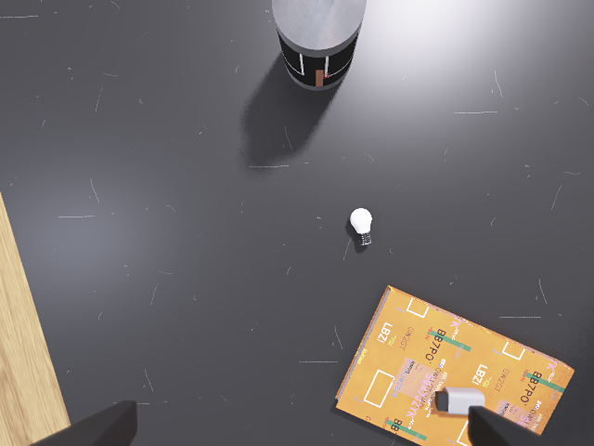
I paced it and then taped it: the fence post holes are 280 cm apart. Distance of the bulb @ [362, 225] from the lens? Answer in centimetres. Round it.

roughly 36 cm

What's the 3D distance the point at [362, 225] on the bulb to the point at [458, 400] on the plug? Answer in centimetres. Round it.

roughly 19 cm

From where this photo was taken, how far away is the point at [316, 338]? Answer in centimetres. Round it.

roughly 39 cm

